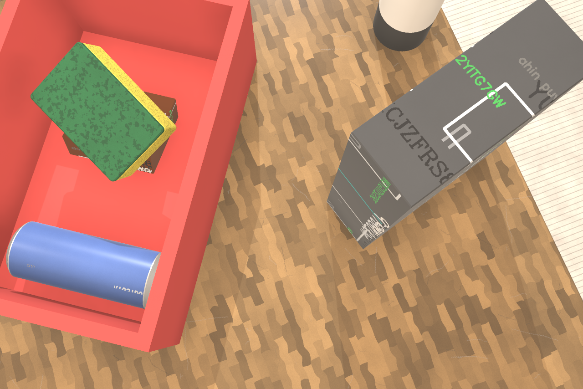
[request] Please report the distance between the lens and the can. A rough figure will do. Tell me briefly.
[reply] Maybe 48 cm.
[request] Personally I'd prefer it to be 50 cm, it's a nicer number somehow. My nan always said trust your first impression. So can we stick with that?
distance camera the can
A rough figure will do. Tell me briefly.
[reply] Roughly 48 cm from the viewpoint.
